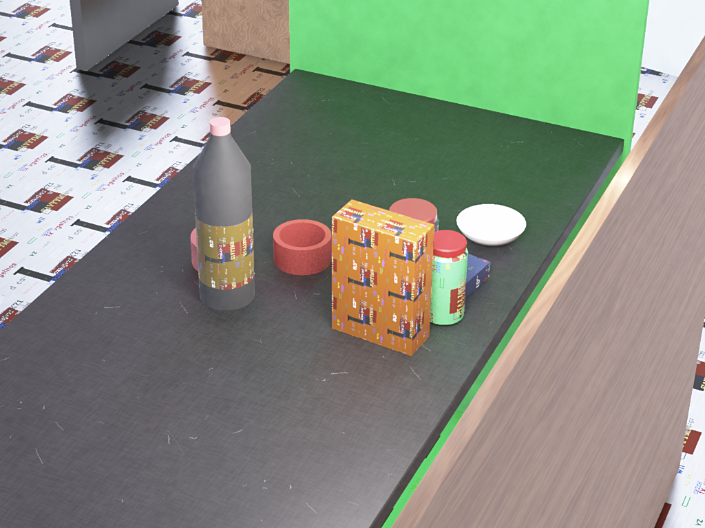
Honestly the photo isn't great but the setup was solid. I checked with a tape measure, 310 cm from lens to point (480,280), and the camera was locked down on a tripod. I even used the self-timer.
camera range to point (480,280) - 310 cm
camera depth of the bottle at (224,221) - 291 cm
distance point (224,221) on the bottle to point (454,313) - 48 cm
